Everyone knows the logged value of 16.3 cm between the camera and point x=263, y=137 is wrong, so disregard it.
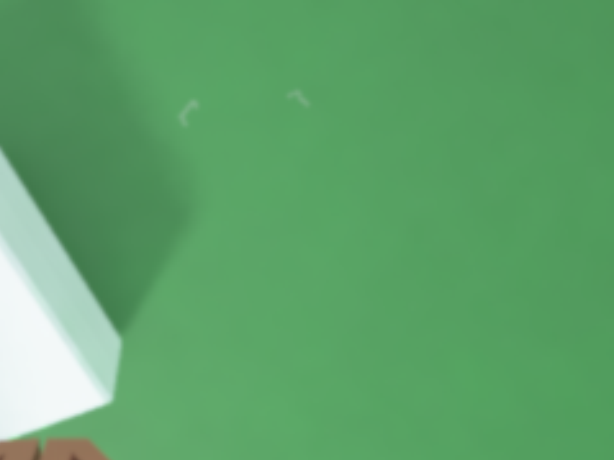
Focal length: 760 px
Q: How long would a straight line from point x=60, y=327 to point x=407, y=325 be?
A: Somewhere around 9.1 cm.
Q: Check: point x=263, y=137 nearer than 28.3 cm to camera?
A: yes
